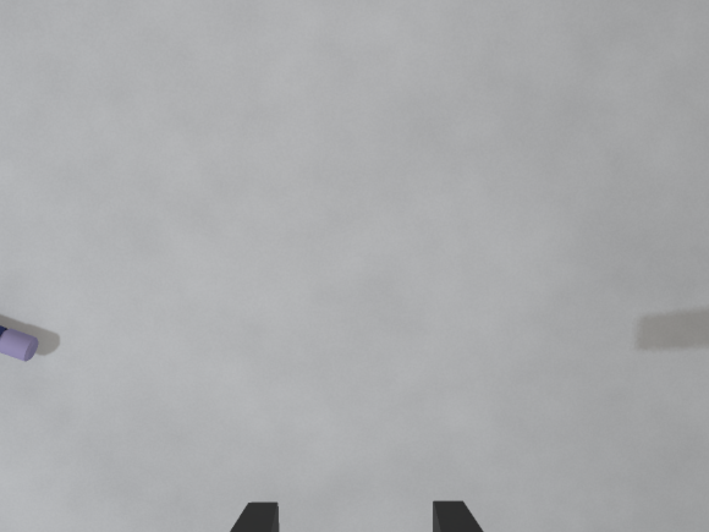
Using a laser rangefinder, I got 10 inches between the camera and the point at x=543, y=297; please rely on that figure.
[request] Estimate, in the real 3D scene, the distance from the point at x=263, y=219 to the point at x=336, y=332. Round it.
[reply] 2 inches
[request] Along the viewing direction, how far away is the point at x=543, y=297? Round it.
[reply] 10 inches
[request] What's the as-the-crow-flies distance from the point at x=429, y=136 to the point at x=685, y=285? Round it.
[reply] 4 inches
